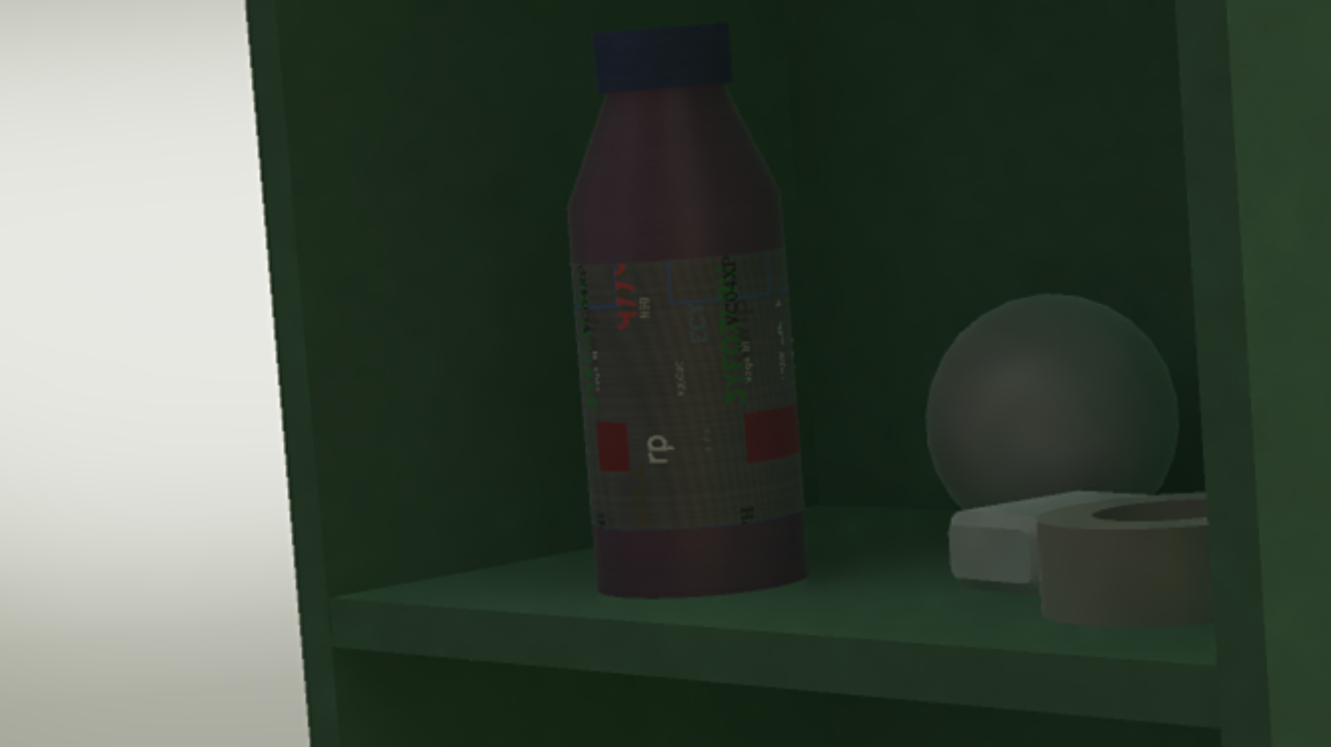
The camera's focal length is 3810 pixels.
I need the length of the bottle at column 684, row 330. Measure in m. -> 0.123
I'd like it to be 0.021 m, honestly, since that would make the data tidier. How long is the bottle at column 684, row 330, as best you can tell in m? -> 0.123
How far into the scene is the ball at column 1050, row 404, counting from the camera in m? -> 0.829
